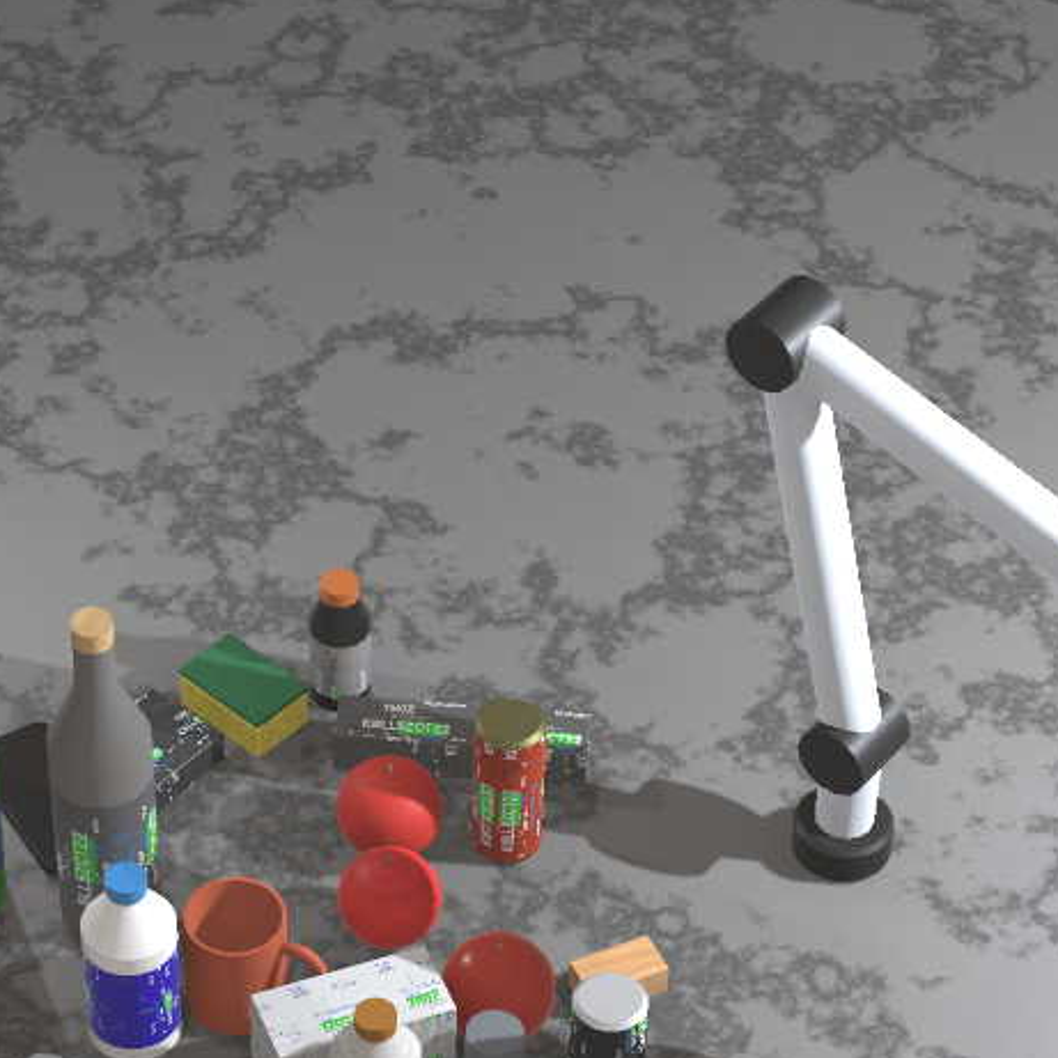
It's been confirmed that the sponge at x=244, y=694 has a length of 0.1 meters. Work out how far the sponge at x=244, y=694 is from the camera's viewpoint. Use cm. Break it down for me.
Real span = 10.0 cm (given)
Edges: (195, 659), (295, 732)
Apparent span = √((295 - 195)² + (732 - 659)²) = 124 px
Focal length ≈ 3980 px
Distance from the camera = focal length · real span / apparent span = 3980 · 10.0 / 124 = 321.0 cm
